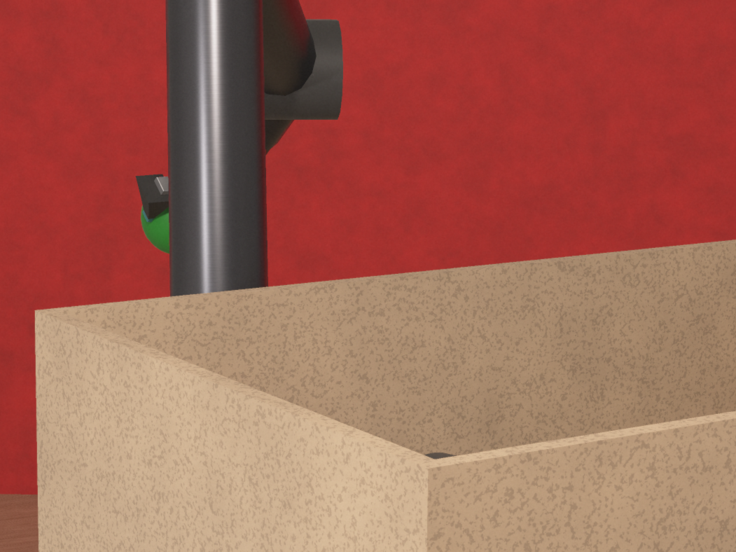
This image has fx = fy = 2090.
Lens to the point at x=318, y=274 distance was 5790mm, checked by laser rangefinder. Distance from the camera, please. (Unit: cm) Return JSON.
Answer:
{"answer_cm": 579}
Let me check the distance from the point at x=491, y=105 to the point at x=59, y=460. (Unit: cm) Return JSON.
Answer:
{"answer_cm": 419}
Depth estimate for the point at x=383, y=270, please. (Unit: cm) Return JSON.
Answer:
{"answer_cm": 578.4}
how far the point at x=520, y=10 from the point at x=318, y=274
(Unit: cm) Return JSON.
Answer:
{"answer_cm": 91.3}
